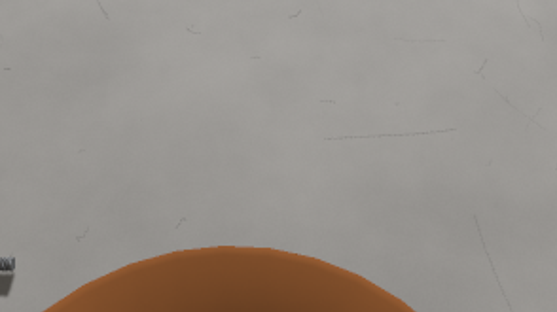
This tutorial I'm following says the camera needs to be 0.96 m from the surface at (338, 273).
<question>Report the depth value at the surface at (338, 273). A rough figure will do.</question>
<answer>0.22 m</answer>
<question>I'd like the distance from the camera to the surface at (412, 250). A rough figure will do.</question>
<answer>0.25 m</answer>
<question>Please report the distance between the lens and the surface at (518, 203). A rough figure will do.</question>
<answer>0.26 m</answer>
